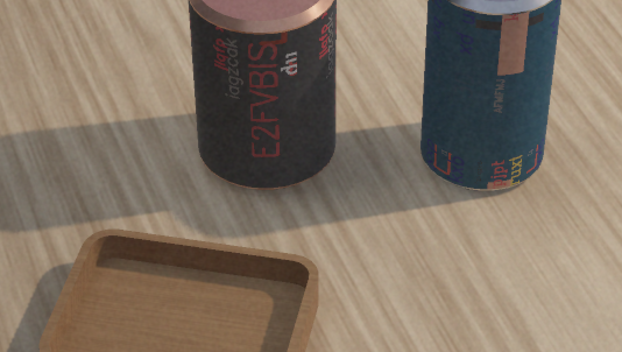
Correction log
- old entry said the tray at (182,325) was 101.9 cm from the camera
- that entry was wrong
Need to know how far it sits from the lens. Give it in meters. 0.802m
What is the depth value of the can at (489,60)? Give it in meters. 0.814m
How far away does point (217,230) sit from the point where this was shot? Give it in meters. 0.856m
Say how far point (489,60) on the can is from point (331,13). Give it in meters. 0.082m
